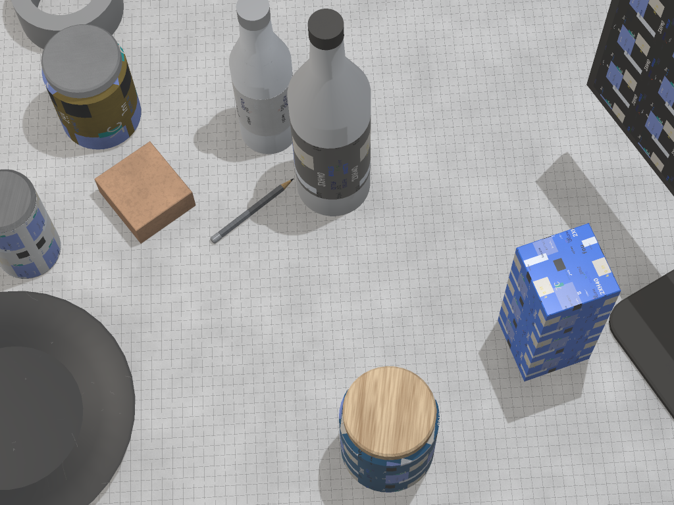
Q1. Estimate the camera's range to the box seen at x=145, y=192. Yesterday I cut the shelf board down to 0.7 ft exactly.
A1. 4.5 ft

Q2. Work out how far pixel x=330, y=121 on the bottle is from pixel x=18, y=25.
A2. 1.5 ft

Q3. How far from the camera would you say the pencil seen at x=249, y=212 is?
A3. 4.6 ft

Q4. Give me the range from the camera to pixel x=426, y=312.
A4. 4.4 ft

